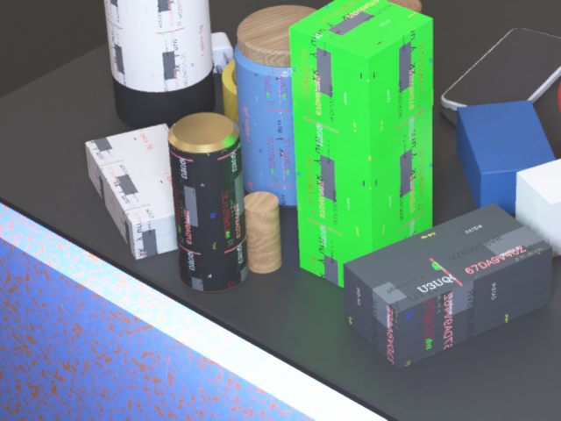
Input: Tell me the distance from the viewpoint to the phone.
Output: 1.76 m.
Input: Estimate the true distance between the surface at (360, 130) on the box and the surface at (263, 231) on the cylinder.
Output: 0.14 m.
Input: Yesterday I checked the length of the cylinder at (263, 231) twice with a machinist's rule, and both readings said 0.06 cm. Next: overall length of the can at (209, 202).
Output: 0.14 m.
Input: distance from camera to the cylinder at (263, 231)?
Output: 1.51 m.
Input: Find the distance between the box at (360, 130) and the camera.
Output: 1.42 m.
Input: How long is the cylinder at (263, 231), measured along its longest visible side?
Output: 0.06 cm can't be right. It looks like about 0.06 m.
